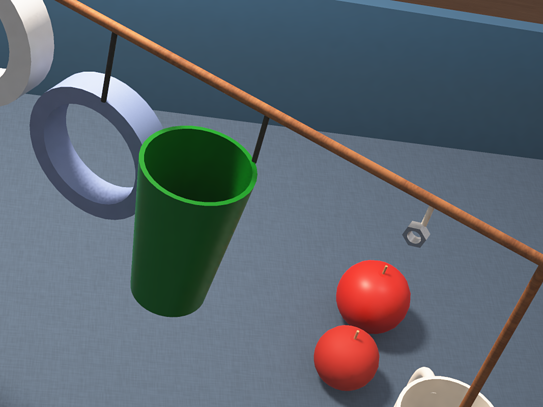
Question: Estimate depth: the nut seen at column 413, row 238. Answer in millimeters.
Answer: About 636mm

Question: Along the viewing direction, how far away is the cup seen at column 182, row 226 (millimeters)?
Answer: About 644mm

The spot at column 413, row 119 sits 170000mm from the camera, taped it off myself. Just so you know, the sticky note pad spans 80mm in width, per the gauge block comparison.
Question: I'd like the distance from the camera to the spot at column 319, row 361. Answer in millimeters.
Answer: About 1002mm

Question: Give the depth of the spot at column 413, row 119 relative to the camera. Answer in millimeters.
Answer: About 1469mm, going by the photo. Is 170000mm a typo?

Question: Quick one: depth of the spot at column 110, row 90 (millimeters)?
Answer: About 715mm

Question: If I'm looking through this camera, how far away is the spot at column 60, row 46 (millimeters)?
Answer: About 1340mm

